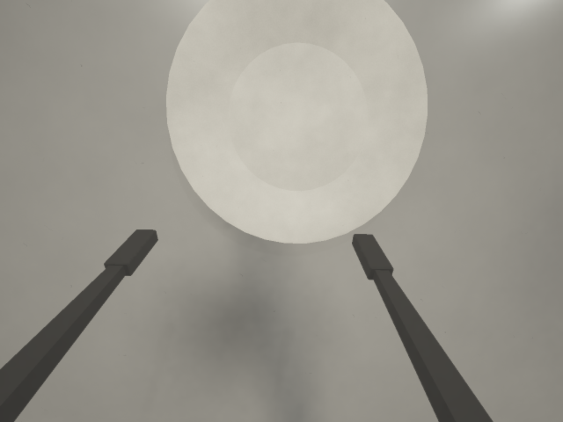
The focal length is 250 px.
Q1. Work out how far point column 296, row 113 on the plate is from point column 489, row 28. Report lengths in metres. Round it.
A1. Roughly 0.2 metres in a straight line.

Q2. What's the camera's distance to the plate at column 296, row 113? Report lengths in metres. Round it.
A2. Roughly 0.24 metres.

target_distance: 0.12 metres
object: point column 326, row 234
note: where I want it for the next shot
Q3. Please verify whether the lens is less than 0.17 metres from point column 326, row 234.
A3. No.

